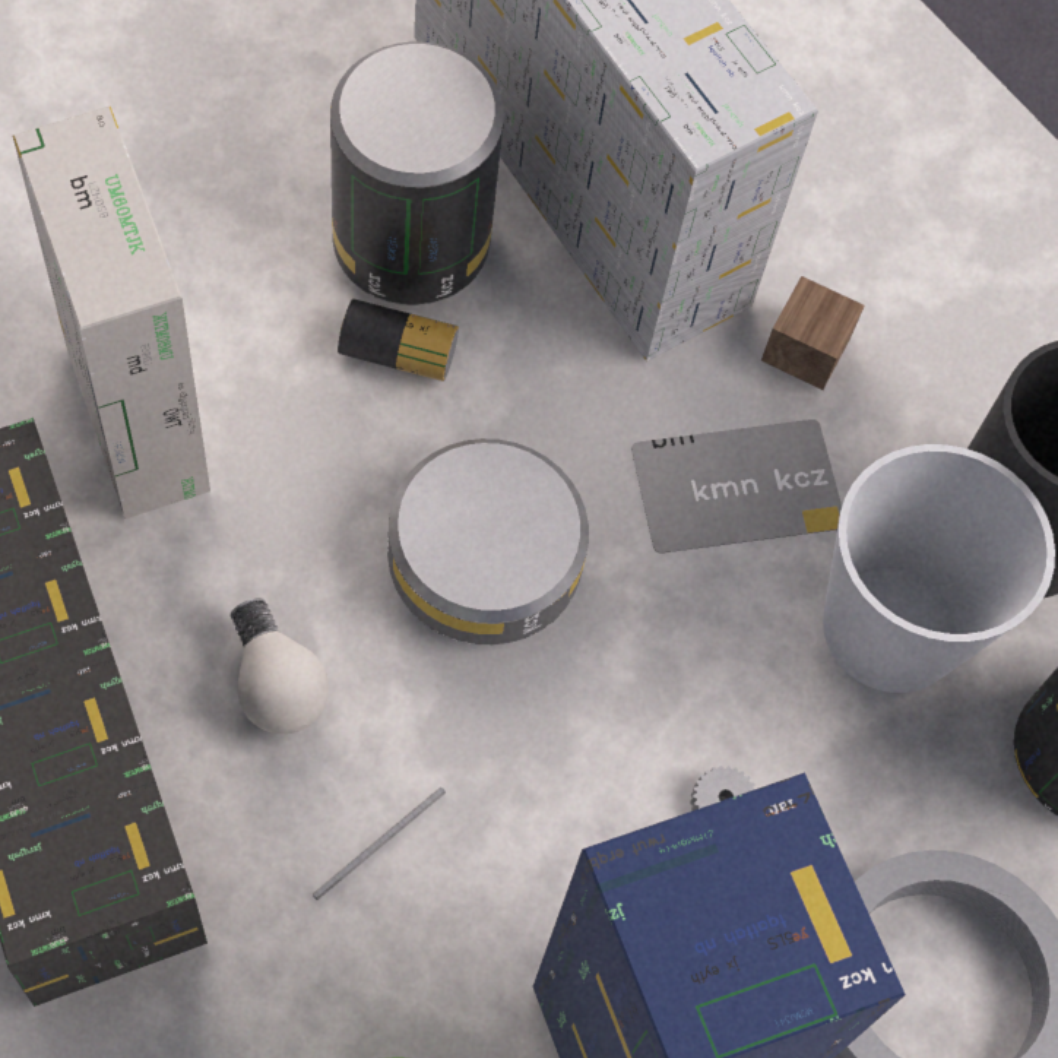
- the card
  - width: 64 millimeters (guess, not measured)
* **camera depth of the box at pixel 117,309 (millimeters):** 795
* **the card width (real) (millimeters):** 53
